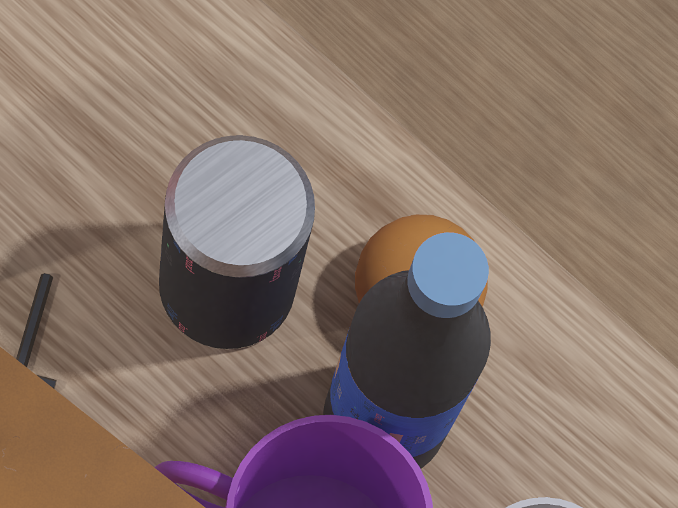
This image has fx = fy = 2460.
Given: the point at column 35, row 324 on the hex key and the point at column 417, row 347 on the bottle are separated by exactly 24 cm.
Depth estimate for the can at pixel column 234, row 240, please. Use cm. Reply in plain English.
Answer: It's 106.8 cm away.
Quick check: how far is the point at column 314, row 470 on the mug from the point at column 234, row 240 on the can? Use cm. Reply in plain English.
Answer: I get 13.8 cm.
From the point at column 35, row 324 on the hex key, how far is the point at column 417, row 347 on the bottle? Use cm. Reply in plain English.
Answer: It's 24 cm, as stated.
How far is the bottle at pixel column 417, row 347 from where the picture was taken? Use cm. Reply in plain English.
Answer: 100.6 cm from the camera.
